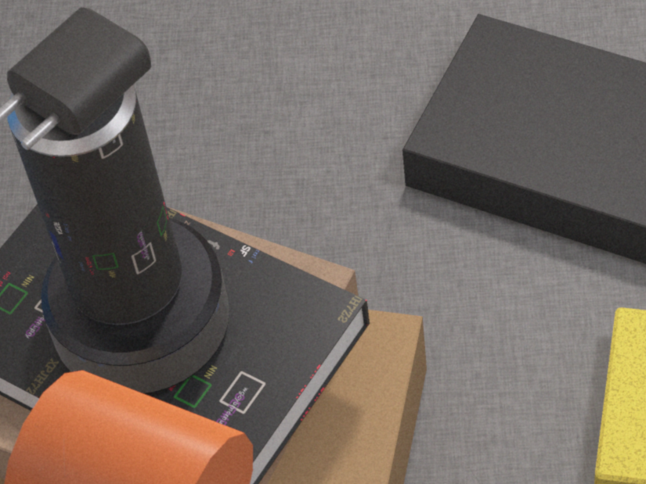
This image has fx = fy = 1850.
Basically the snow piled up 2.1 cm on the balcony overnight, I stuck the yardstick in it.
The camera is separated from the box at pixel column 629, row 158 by 101.9 cm.
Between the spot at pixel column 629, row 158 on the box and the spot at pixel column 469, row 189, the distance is 9.1 cm.
